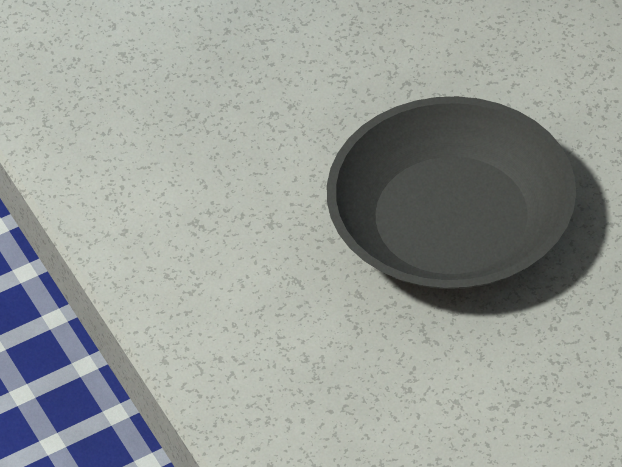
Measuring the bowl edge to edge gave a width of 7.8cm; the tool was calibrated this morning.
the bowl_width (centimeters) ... 7.8
